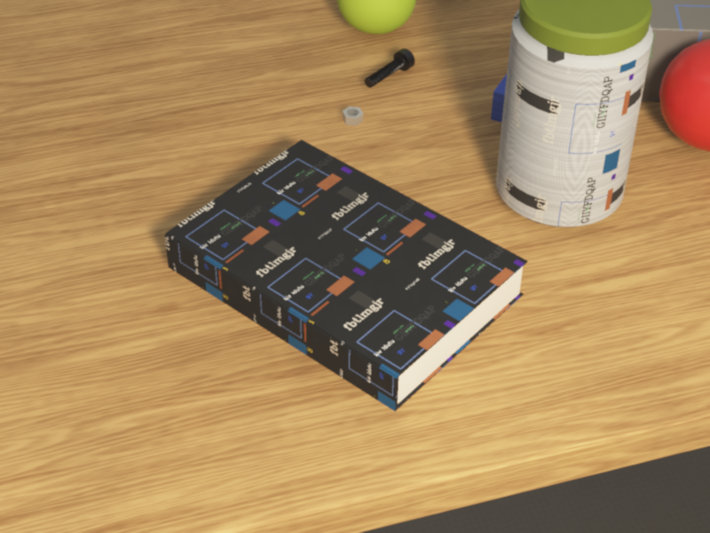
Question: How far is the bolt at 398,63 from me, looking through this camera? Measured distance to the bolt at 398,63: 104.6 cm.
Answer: 104.6 cm

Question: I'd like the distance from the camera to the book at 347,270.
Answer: ~84.4 cm

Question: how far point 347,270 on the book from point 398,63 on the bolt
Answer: ~26 cm

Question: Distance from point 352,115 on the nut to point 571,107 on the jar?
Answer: ~21.7 cm

